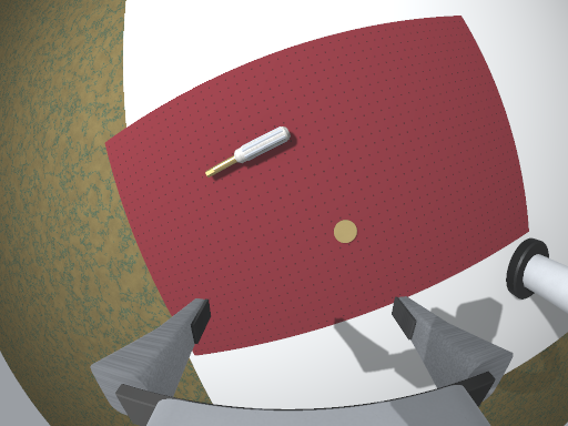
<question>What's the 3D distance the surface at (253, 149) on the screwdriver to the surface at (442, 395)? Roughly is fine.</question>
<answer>24 centimetres</answer>
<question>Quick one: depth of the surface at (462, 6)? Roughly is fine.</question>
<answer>20 centimetres</answer>
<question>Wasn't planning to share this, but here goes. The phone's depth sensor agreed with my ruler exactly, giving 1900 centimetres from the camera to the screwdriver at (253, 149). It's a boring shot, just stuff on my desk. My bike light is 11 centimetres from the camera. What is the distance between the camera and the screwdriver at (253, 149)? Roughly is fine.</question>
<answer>It looks closer to 24 centimetres, so I'd double-check that 1900 centimetres.</answer>
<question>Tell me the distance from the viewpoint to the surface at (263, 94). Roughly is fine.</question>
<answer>25 centimetres</answer>
